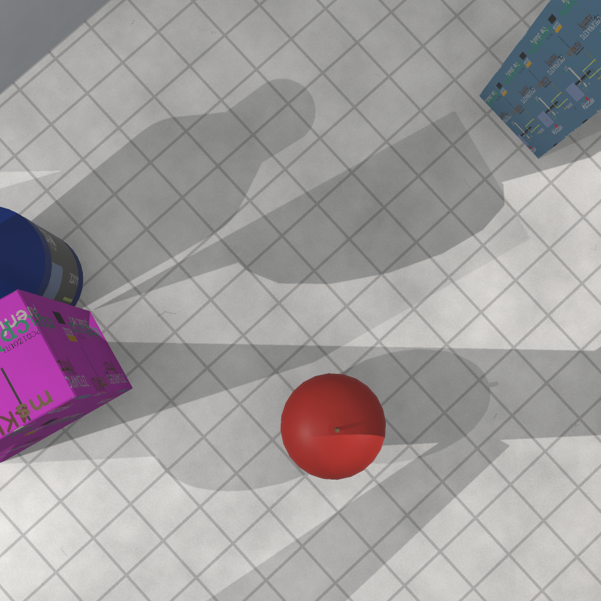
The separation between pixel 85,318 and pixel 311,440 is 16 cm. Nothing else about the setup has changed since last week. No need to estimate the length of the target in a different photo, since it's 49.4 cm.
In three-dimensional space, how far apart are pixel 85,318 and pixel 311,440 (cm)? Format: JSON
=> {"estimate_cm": 16}
